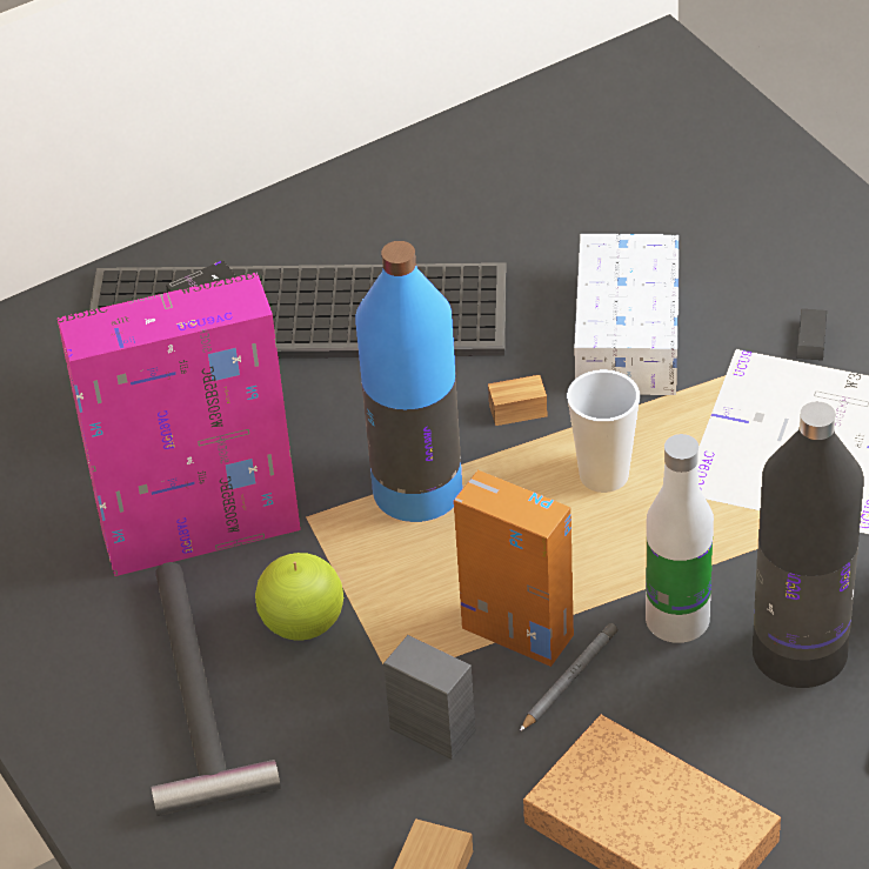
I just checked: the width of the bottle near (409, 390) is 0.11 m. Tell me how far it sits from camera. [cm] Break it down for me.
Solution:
Real size = 11.0 cm (as stated)
Edge pixels: (362, 385), (455, 377)
Apparent size = √((455 - 362)² + (385 - 377)²) = 93 px
Focal length ≈ 2640 px
Distance = focal length × real size / apparent size = 2640 × 11.0 / 93 = 312.3 cm
